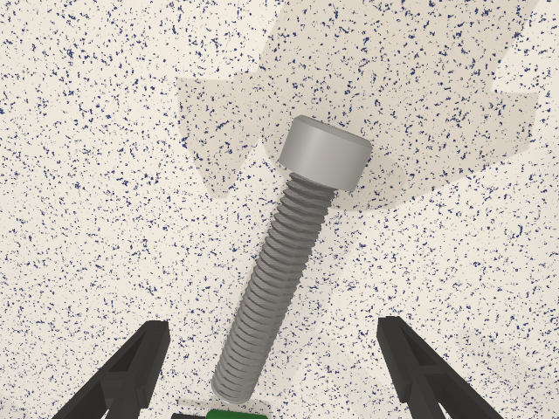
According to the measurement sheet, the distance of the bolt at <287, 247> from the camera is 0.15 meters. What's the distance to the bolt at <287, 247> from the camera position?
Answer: 0.15 meters.
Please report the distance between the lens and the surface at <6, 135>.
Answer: 0.173 meters.
